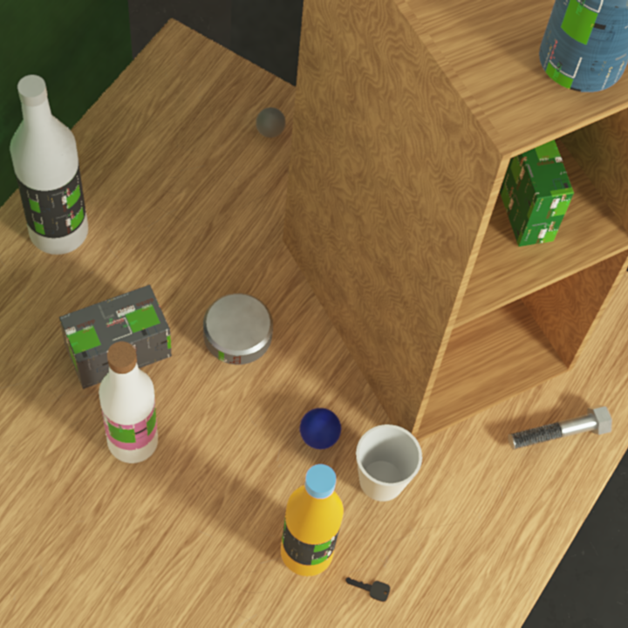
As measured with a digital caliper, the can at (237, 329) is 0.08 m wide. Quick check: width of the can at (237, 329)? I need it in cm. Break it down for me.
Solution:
Actual span = 8.0 cm (as stated)
Answer: 8.0 cm
